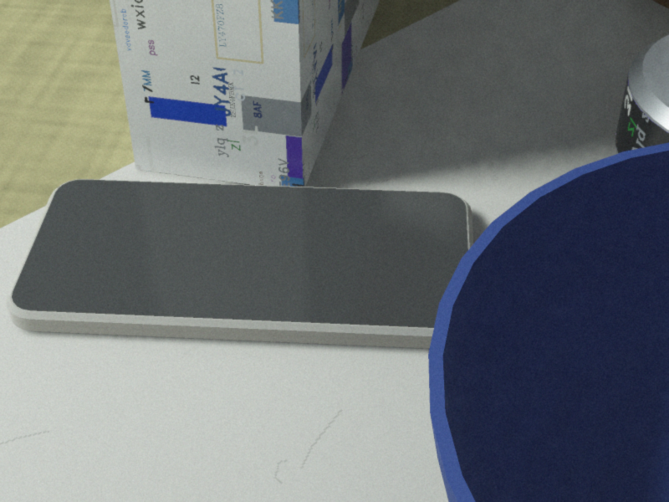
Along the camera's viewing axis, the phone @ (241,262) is 330 mm out.
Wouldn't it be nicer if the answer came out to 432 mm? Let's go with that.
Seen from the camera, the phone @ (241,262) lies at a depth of 330 mm.
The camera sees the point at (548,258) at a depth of 270 mm.
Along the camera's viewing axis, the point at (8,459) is 283 mm out.
